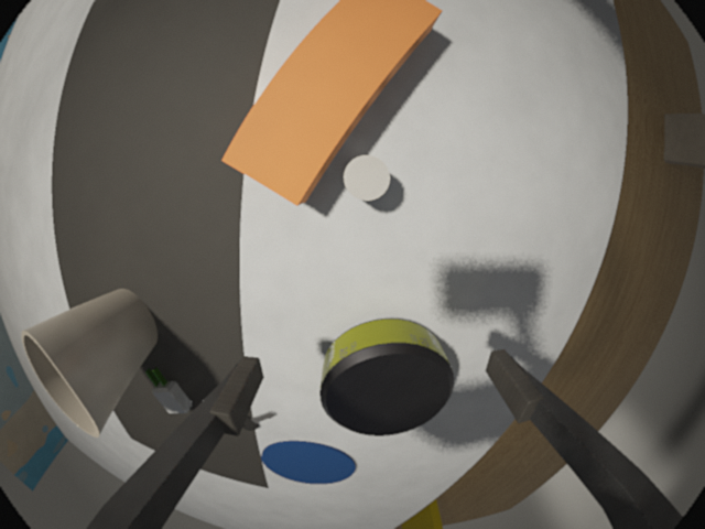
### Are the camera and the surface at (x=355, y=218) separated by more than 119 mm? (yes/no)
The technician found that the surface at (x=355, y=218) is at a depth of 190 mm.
yes

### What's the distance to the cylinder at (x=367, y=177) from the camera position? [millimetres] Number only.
152

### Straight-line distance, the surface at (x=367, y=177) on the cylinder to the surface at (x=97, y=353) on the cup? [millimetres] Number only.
249

